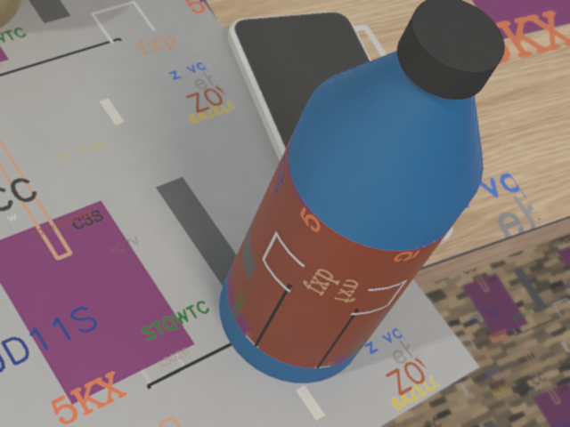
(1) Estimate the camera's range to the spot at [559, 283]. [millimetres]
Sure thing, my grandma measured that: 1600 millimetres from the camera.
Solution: The depth is 1600 millimetres.
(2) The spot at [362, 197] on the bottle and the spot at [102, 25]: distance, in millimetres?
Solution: Straight line: 231 millimetres.
